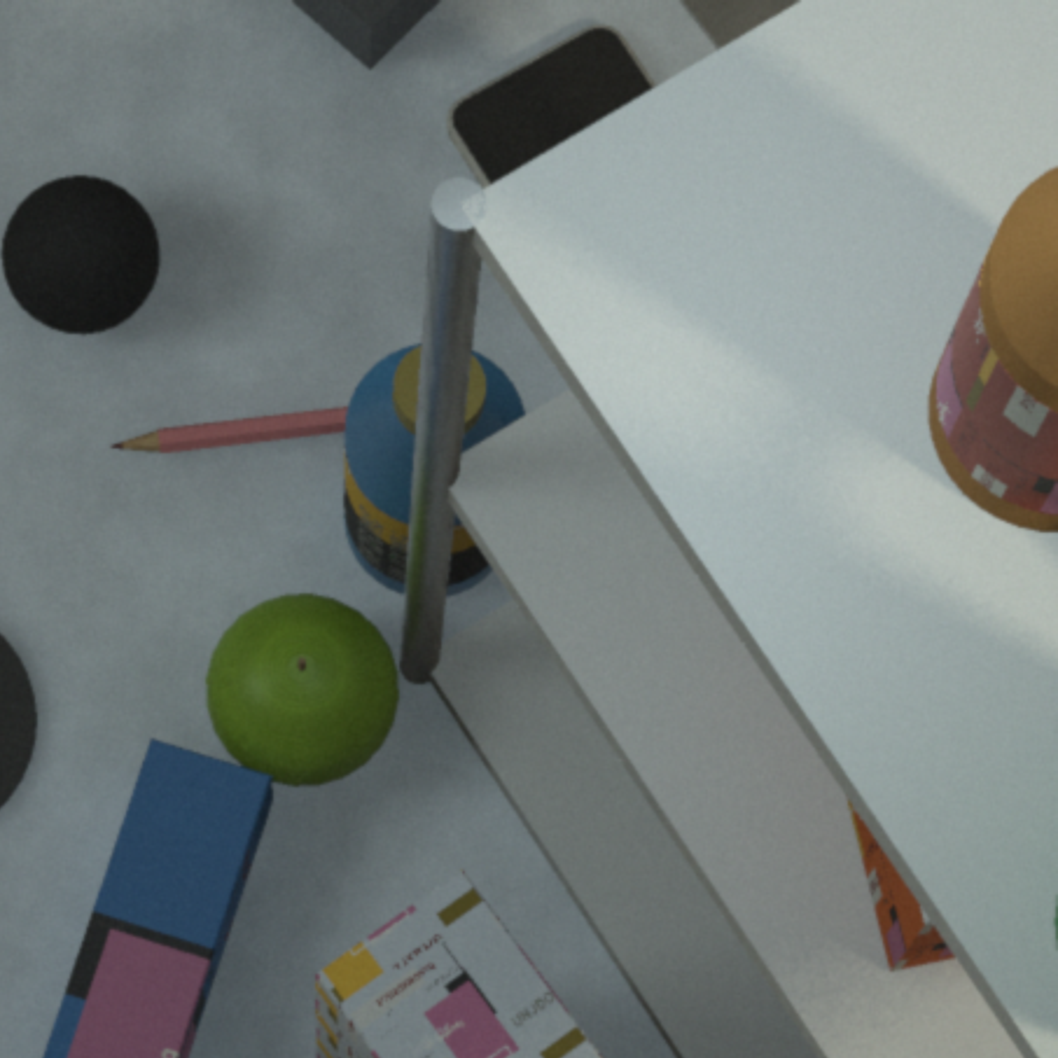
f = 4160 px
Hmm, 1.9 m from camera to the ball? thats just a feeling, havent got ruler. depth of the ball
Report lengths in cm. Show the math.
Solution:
Actual size ≈ 5.5 cm
Edges: (3, 254), (159, 254)
Size in pixels = 159 - 3 = 156 px
Distance = focal length * actual size / size in pixels = 4160 * 5.5 / 156 = 146.7 cm
